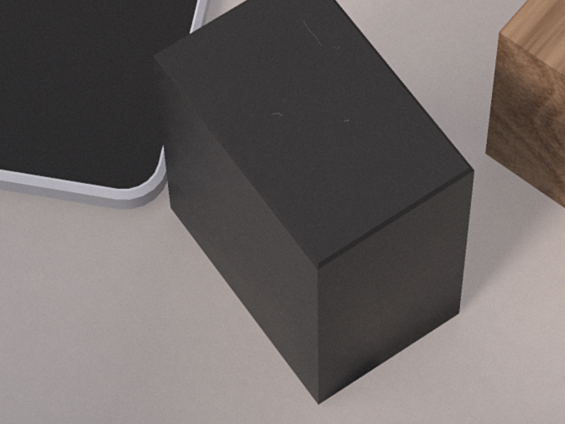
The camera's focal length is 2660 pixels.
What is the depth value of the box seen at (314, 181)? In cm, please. 54.5 centimeters
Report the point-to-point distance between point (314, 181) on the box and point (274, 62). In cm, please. 2.9 centimeters
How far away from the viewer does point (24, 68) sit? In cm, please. 63.3 centimeters
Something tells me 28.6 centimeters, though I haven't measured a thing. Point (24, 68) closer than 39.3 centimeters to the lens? No
